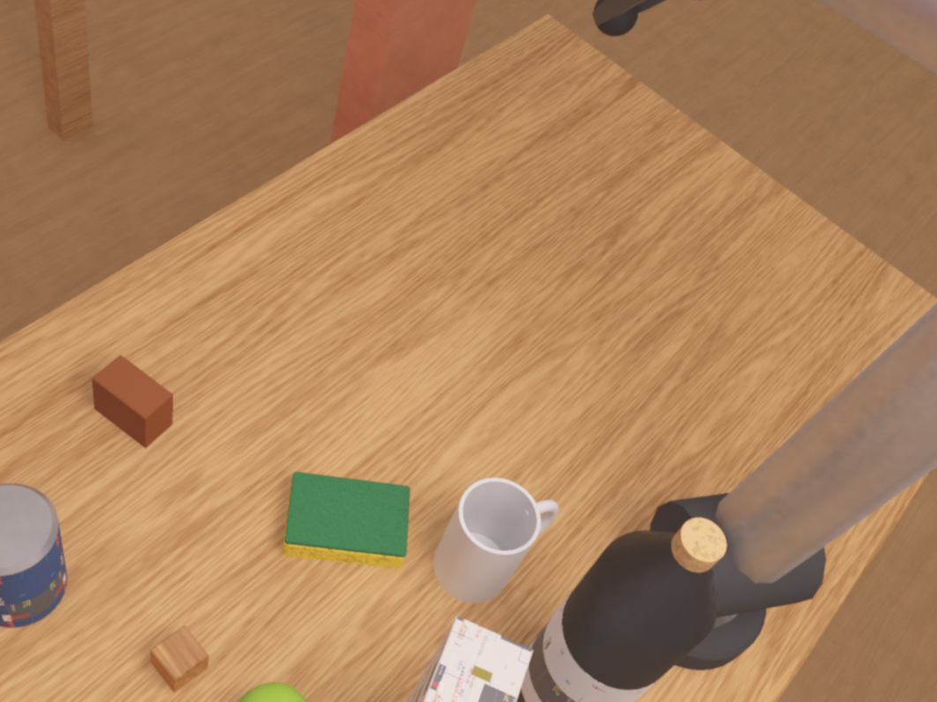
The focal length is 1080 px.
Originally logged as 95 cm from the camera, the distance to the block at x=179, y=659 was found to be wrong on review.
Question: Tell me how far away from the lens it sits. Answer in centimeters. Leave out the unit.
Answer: 84

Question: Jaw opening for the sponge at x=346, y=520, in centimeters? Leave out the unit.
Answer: 7

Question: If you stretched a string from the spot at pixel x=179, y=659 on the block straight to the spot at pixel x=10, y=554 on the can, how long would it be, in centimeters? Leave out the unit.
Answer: 15

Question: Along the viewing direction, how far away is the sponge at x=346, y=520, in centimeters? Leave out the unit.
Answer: 94

